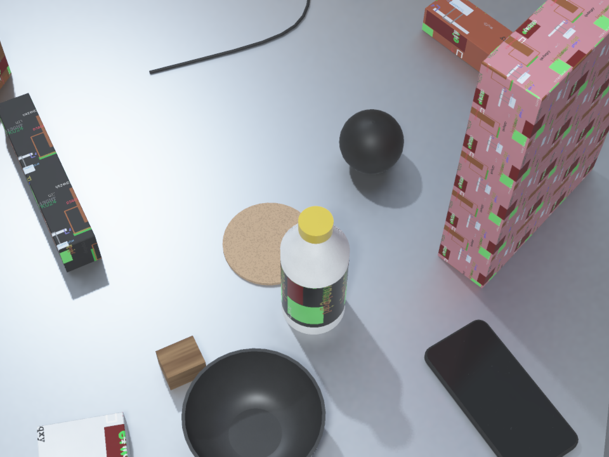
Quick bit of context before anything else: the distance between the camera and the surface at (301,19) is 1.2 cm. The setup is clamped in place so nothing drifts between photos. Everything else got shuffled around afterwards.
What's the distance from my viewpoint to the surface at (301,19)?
Roughly 1.221 meters. The 1.2 cm figure must have the wrong number or unit.

